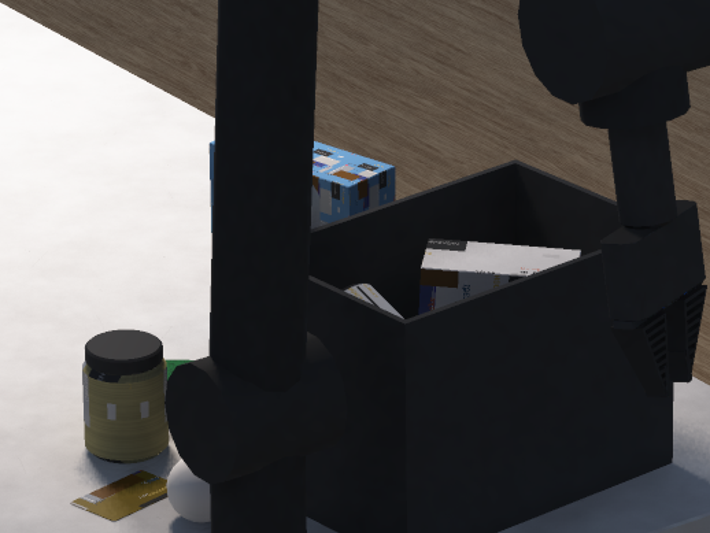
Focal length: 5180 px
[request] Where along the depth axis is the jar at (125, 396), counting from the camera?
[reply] 14 ft
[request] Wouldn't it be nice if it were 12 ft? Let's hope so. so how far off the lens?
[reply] 14 ft
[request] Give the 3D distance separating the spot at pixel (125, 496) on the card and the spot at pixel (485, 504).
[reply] 1 ft
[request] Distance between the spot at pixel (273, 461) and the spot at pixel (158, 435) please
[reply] 1 ft
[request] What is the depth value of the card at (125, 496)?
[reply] 14 ft
